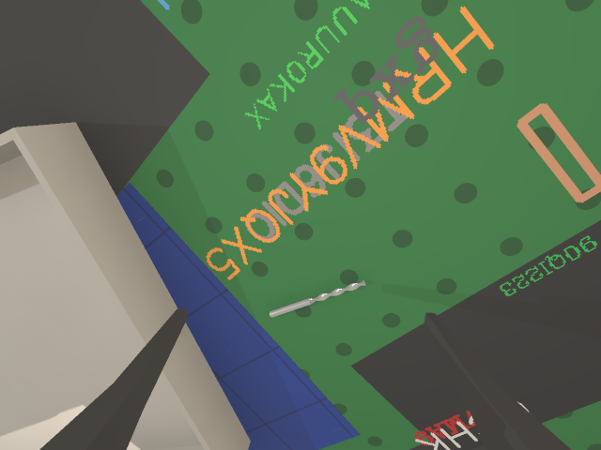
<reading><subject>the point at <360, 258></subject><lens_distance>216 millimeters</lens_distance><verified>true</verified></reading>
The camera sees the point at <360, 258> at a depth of 216 millimeters.
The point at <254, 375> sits 273 millimeters from the camera.
